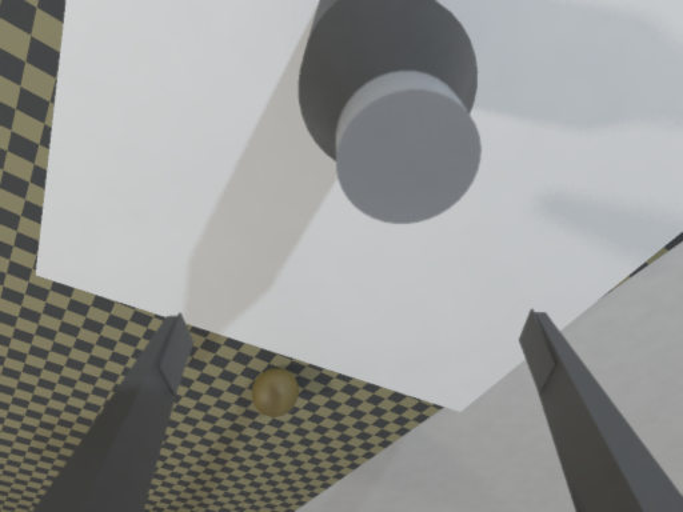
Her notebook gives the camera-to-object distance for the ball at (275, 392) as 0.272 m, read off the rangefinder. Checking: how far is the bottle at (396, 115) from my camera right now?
Depth: 0.064 m.
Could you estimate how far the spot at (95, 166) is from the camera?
That's 0.201 m.
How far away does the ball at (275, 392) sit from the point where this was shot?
0.272 m from the camera.
